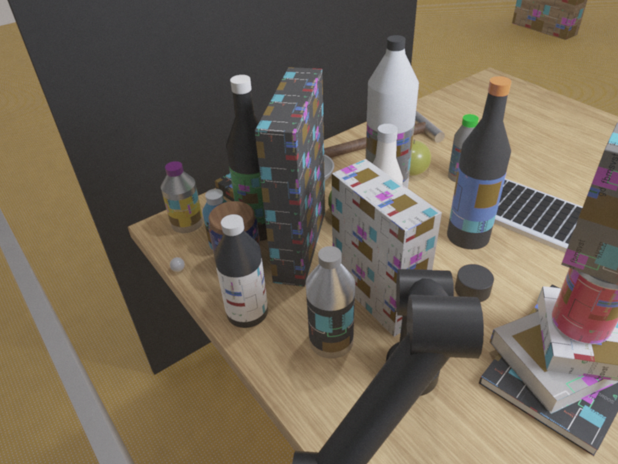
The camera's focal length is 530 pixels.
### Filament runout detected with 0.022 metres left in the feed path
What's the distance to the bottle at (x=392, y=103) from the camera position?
~0.916 metres.

